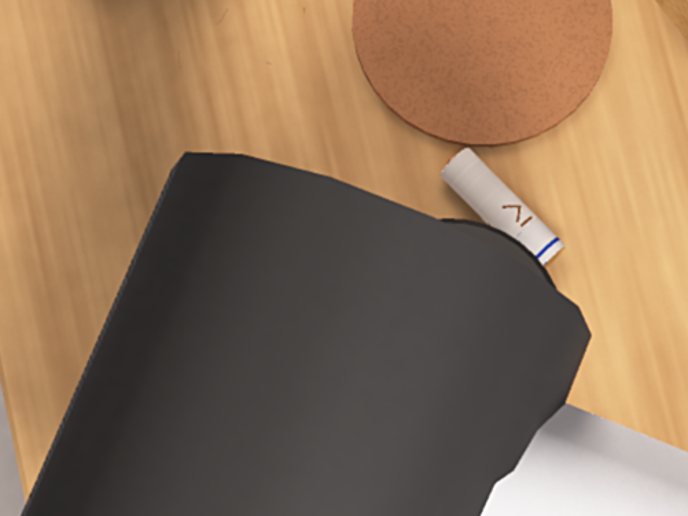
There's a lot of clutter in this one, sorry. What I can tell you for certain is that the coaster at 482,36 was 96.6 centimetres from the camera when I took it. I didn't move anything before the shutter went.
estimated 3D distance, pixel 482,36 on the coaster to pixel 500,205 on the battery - 6.9 centimetres.
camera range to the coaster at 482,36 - 96.6 centimetres.
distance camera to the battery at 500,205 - 94.1 centimetres.
